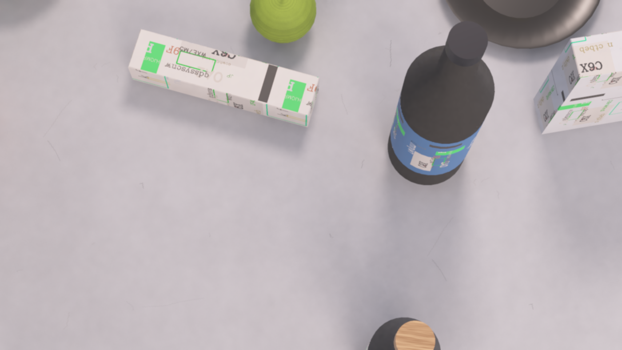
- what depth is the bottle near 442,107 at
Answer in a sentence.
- I'd say 100.1 centimetres.
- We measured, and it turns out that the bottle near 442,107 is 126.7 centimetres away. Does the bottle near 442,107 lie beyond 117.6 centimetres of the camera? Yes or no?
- Yes
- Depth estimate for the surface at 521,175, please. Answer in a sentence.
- The depth is 152.9 centimetres.
